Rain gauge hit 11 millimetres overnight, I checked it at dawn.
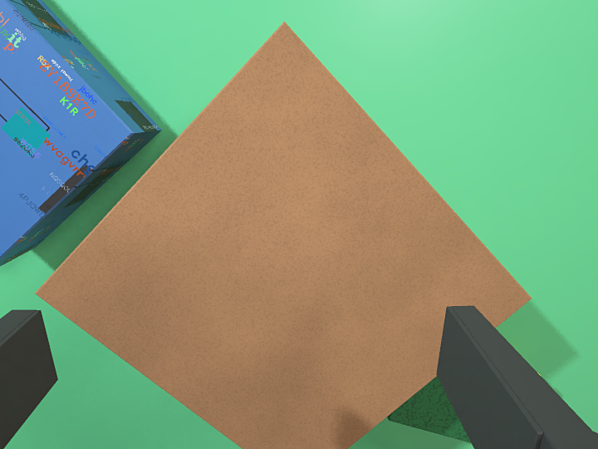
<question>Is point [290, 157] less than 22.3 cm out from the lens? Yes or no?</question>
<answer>Yes.</answer>
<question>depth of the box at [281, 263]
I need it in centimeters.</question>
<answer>17 cm.</answer>
